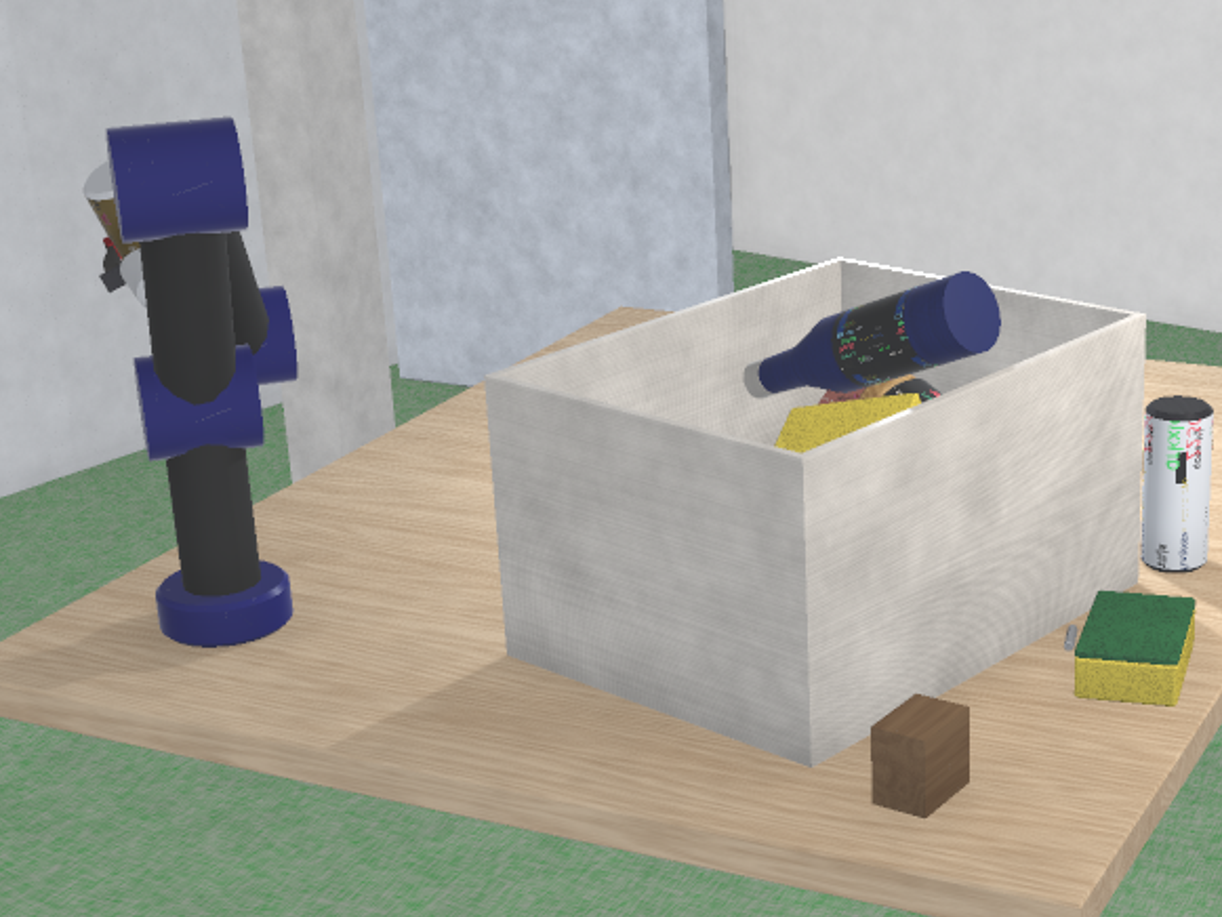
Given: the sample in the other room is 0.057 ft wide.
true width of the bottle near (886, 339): 0.2 ft
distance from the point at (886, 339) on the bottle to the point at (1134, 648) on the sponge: 0.9 ft
